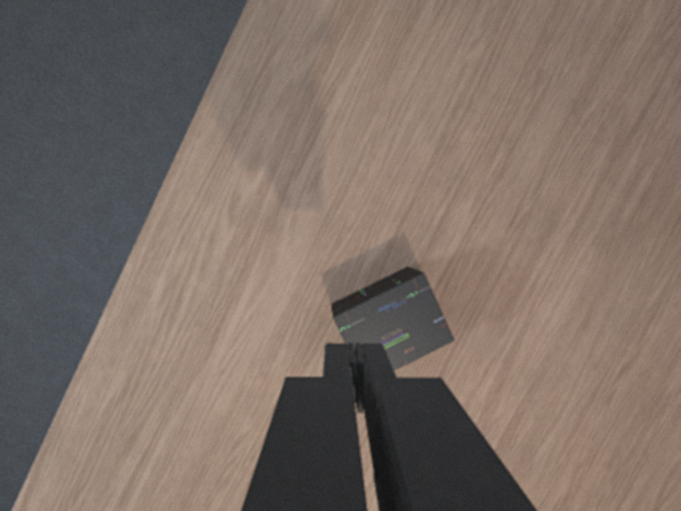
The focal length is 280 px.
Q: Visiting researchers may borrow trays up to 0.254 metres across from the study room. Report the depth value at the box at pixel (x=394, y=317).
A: 0.217 metres
